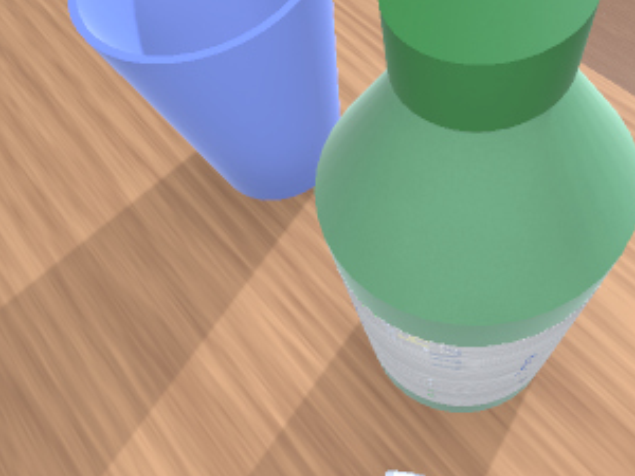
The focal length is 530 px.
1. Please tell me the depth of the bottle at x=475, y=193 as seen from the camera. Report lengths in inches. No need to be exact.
3
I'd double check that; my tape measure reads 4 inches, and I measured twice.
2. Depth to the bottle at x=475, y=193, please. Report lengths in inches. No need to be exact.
4
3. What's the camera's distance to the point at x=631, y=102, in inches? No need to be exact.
11
